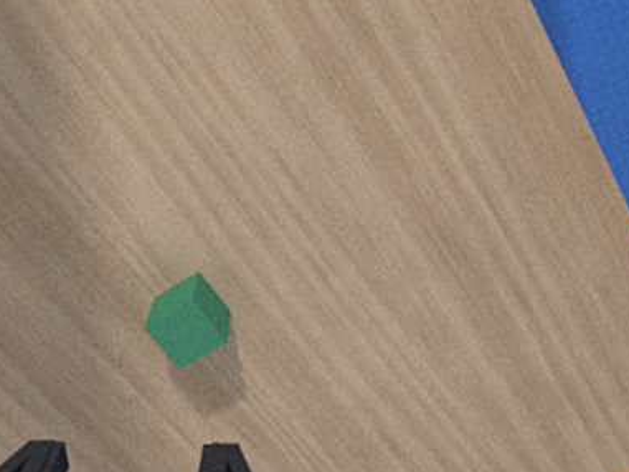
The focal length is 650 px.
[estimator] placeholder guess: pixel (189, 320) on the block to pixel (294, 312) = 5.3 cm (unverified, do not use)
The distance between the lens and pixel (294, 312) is 34.1 cm.
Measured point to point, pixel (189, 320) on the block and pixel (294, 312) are 6 cm apart.
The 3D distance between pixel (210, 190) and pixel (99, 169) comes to 5.3 cm.
